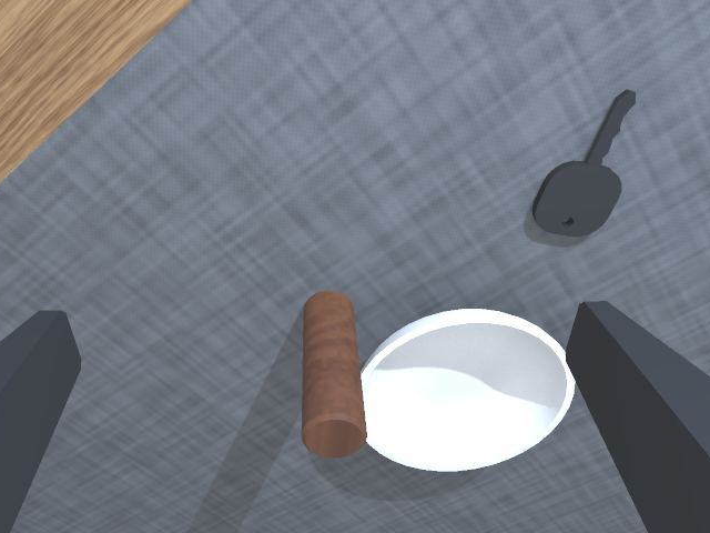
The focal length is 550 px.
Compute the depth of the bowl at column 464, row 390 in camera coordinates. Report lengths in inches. Around 9.5 in.
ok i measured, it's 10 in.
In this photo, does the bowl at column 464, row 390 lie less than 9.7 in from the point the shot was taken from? no
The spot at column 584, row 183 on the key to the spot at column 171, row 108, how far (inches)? Straight line: 5.7 in.
